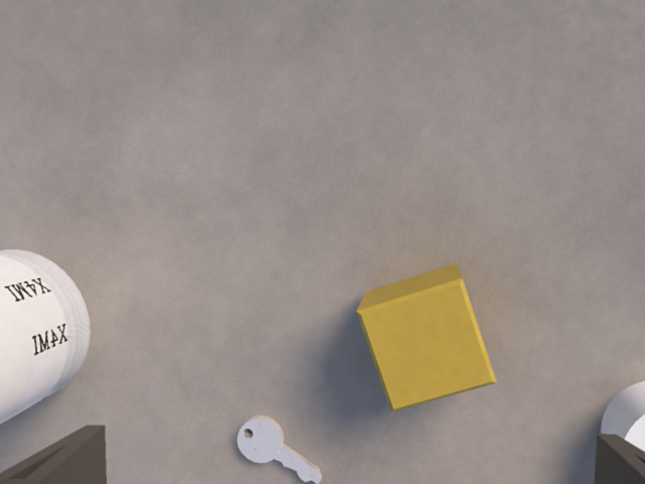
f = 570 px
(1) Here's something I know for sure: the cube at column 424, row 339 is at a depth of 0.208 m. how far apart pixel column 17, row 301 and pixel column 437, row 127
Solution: It comes to 0.188 m.
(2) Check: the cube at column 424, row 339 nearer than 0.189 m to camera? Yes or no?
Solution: No.
